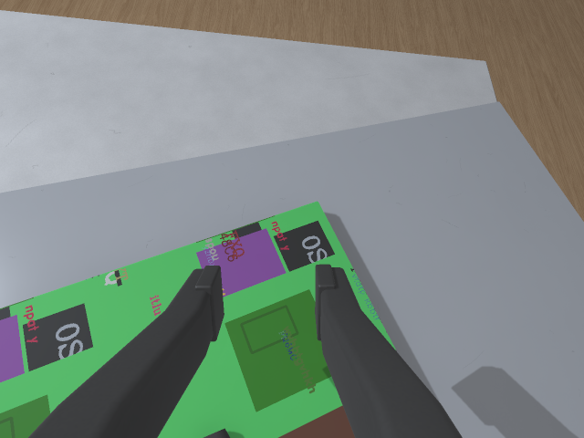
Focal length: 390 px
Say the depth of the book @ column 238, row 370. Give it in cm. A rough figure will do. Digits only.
18
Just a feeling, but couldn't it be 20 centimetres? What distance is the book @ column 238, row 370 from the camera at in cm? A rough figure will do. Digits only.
18
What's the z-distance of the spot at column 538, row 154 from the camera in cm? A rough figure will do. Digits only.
120
